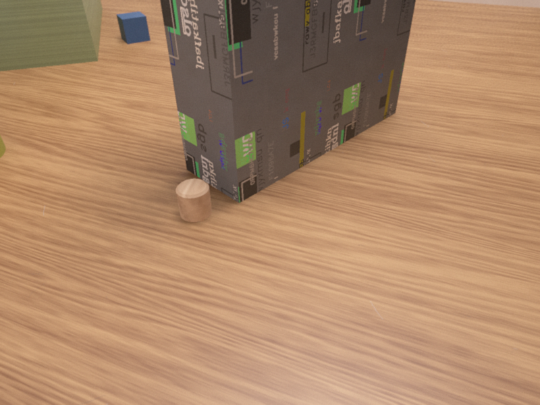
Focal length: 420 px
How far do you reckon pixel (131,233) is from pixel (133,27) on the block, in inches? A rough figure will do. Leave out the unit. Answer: 16
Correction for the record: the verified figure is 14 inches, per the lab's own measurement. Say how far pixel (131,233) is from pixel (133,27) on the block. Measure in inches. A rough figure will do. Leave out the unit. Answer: 14
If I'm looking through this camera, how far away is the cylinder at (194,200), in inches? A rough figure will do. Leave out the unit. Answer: 9
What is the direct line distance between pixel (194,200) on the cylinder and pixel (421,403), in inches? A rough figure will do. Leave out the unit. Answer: 5
